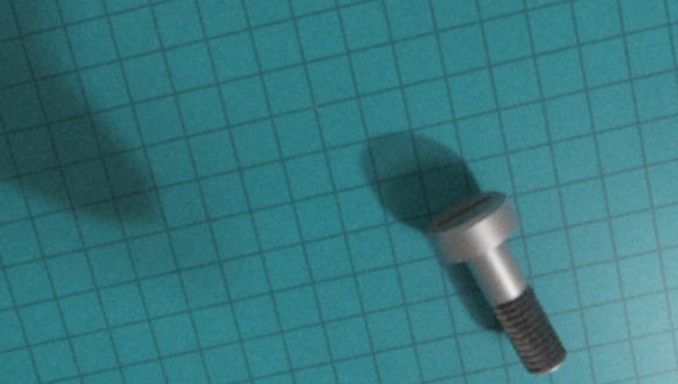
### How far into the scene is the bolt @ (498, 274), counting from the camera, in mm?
Roughly 178 mm

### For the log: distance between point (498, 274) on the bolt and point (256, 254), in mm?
Roughly 65 mm

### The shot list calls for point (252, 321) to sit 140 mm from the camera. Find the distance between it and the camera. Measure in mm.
Roughly 199 mm

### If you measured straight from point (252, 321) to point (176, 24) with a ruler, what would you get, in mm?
Roughly 83 mm

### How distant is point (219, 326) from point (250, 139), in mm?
Roughly 54 mm

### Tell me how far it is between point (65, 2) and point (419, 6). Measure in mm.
Roughly 92 mm

